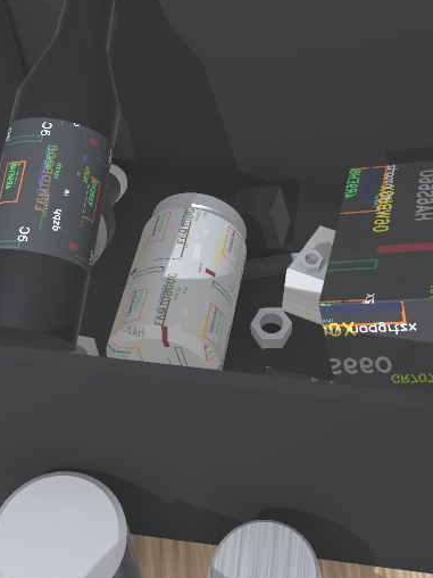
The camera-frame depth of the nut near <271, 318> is 73 centimetres.
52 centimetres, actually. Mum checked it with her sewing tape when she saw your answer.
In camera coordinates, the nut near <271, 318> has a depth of 52 centimetres.
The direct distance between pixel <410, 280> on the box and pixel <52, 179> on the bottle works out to 14 centimetres.
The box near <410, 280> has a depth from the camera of 39 centimetres.
